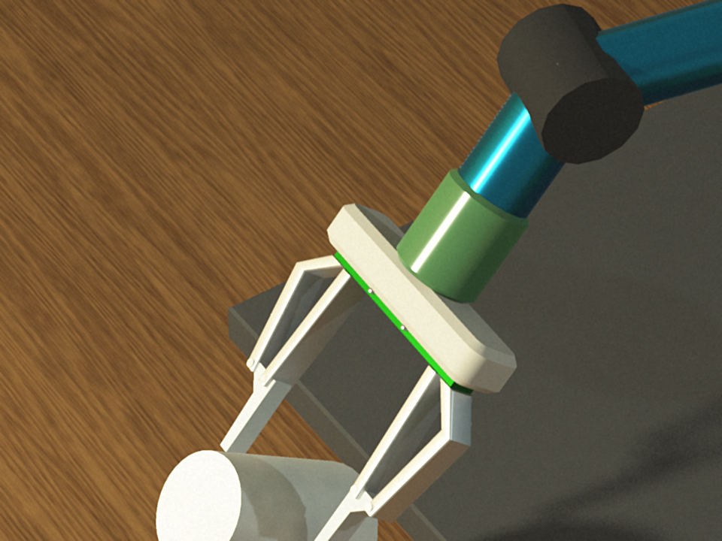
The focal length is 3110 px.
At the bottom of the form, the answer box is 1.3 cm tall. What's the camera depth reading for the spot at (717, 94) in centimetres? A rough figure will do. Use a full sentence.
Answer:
The scene depth at the spot at (717, 94) is 210 cm.
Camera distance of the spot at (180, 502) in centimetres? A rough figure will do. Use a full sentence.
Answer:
The depth of the spot at (180, 502) is 164 cm.
